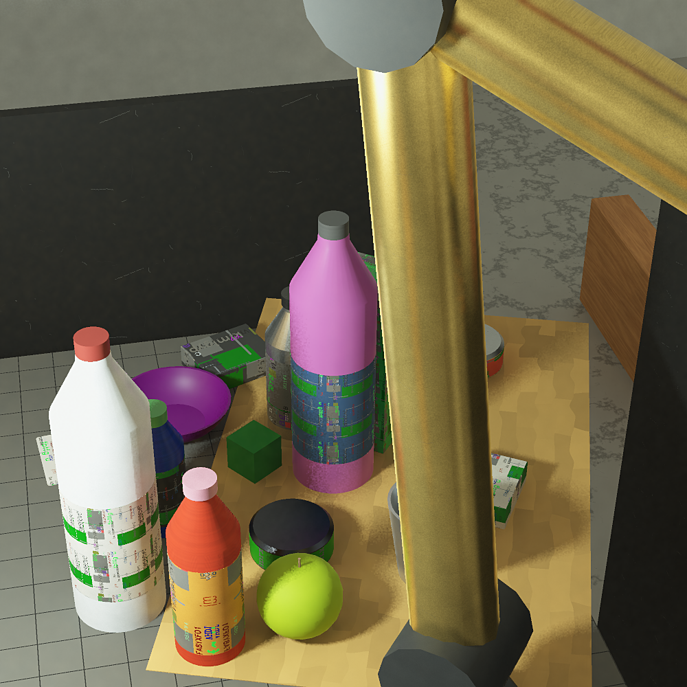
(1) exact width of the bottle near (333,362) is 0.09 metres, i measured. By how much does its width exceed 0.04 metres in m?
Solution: 0.05 metres
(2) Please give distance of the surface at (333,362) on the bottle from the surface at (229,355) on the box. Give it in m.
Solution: 0.3 metres
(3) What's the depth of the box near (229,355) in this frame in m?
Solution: 1.78 metres
